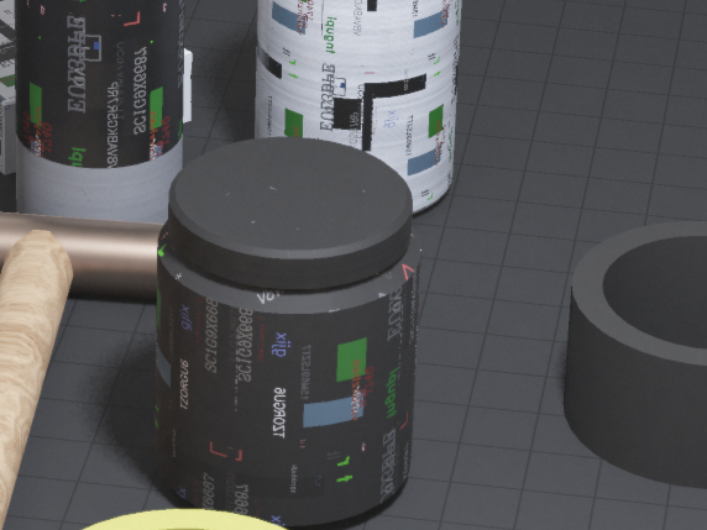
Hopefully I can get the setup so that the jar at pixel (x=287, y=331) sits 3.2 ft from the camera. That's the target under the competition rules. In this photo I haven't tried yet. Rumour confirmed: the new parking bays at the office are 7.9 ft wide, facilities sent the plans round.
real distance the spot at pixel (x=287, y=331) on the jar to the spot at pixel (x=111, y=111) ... 0.6 ft.
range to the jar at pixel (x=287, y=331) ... 4.4 ft.
